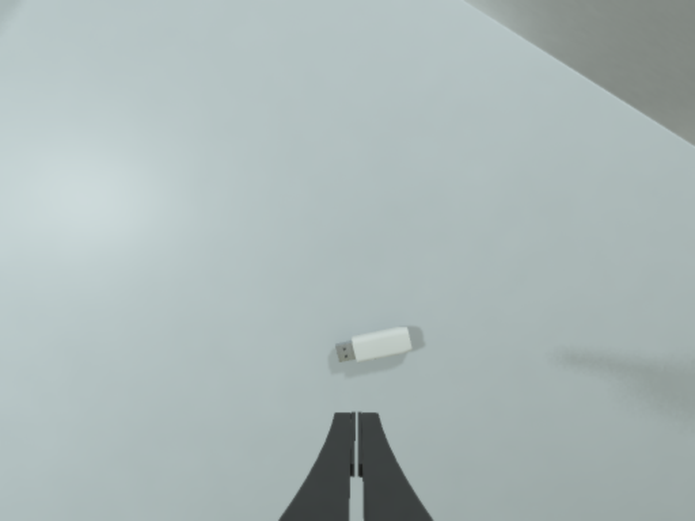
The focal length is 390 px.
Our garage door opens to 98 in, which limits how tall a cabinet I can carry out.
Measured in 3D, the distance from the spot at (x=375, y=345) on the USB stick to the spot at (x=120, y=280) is 7 in.
